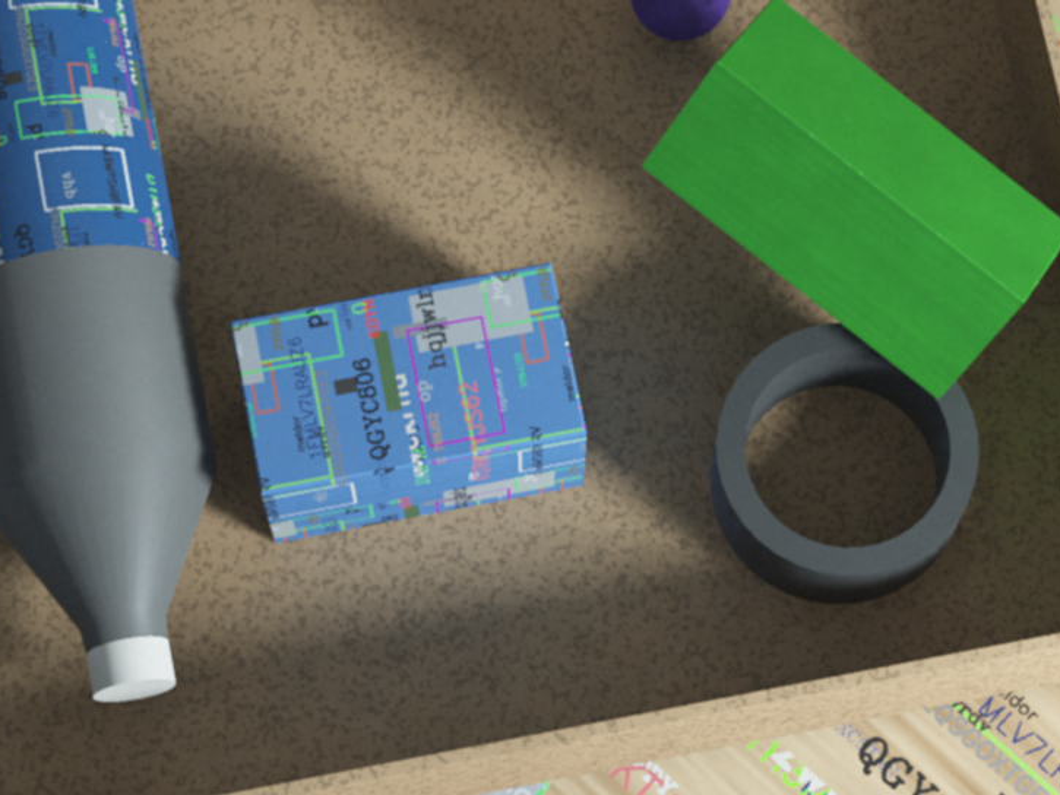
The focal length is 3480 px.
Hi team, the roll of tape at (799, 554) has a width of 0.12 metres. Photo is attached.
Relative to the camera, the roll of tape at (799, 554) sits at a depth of 1.61 metres.
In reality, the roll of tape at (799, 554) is 0.12 metres wide.
